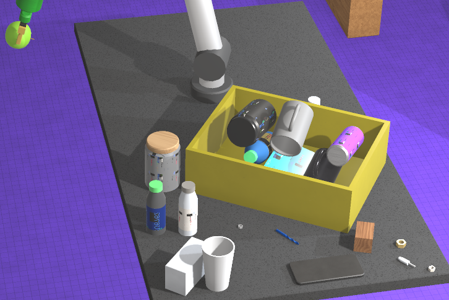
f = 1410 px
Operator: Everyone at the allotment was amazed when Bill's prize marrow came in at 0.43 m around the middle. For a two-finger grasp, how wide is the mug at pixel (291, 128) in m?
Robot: Approx. 0.08 m
